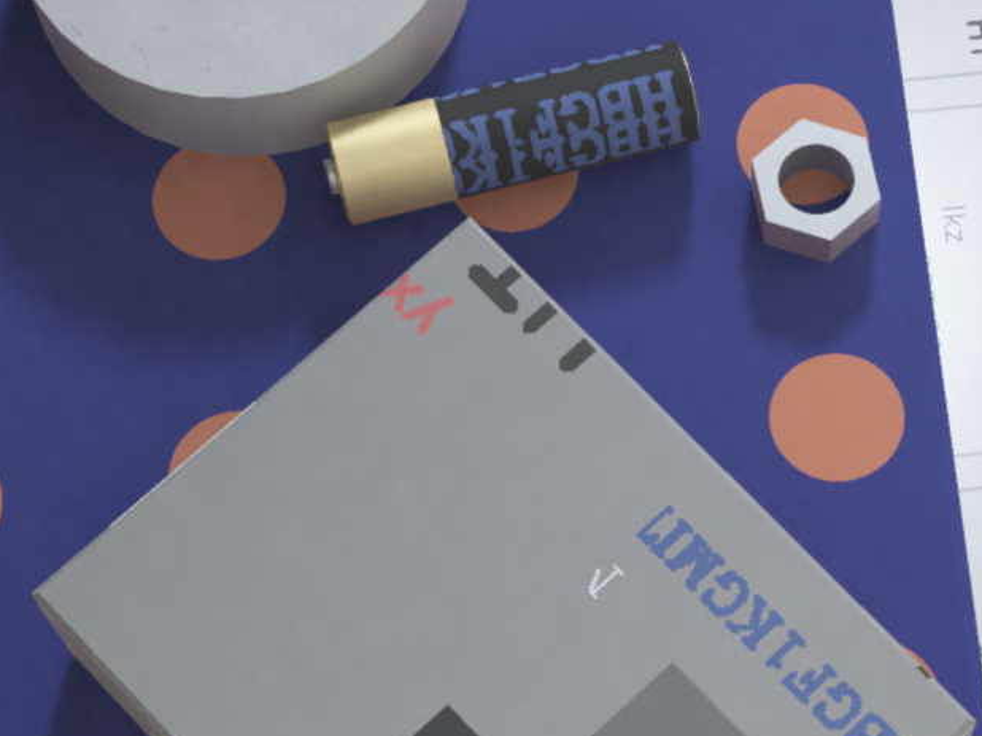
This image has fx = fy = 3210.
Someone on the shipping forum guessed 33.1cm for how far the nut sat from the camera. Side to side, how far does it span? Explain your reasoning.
Distance from the camera ≈ 43.9 cm
Edge pixels: (757, 205), (874, 176)
Size in pixels = √((874 - 757)² + (205 - 176)²) = 121 px
Physical size = distance from the camera · size in pixels / focal length = 43.9 · 121 / 3210 = 1.7 cm
